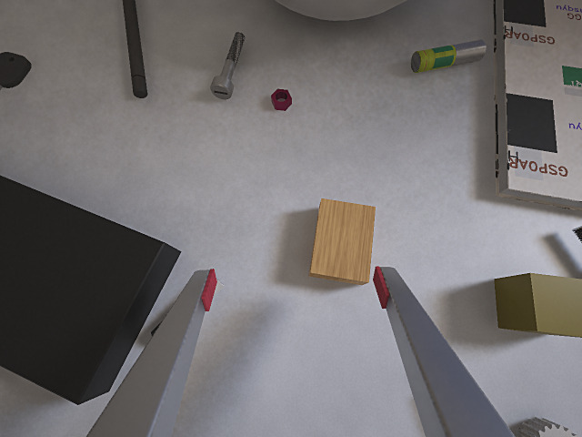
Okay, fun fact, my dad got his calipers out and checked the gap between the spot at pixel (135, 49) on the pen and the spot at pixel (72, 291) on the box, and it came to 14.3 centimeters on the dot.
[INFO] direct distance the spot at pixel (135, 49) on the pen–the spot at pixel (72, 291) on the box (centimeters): 14.3
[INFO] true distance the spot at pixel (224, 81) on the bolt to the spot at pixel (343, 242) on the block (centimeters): 11.1
